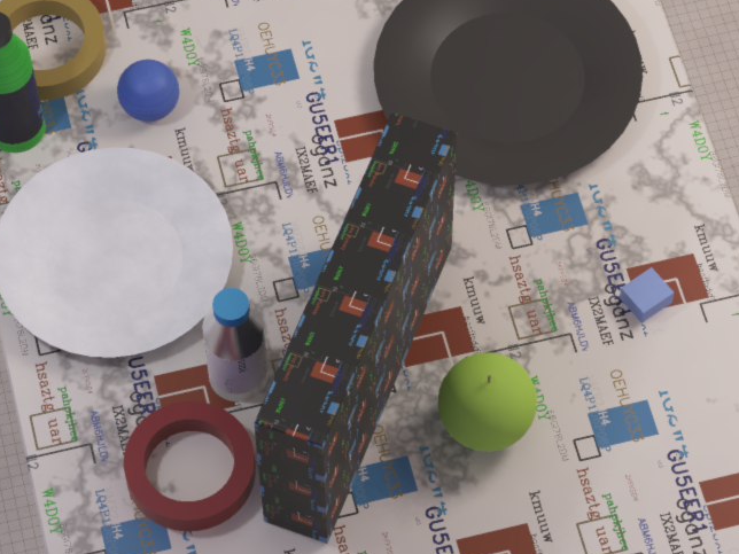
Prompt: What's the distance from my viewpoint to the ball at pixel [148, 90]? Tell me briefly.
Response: Looks like 2.38 m.

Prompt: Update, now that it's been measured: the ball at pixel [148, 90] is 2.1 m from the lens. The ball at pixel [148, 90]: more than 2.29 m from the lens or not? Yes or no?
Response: No.

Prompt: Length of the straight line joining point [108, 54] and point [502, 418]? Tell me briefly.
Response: 0.47 m

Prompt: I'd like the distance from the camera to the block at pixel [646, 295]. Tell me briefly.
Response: The depth is 2.04 m.

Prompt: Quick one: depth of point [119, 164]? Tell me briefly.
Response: It's 2.11 m away.

